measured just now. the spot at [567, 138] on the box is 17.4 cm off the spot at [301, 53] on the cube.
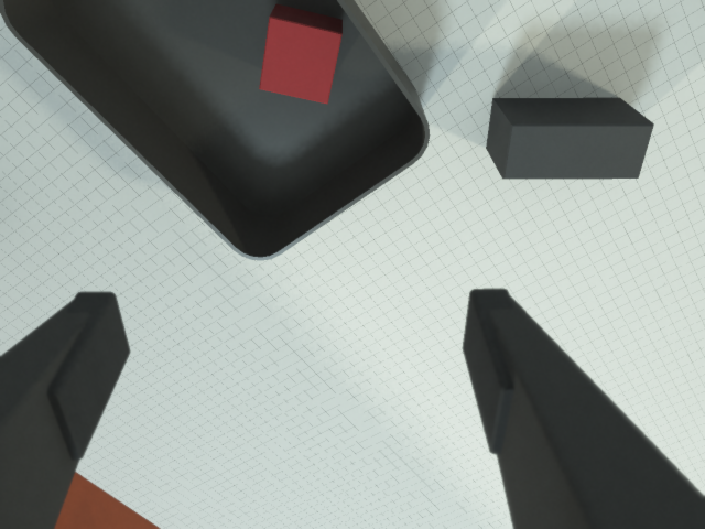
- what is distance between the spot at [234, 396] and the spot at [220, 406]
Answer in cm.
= 1.9
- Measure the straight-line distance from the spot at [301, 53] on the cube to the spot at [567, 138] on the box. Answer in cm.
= 17.4
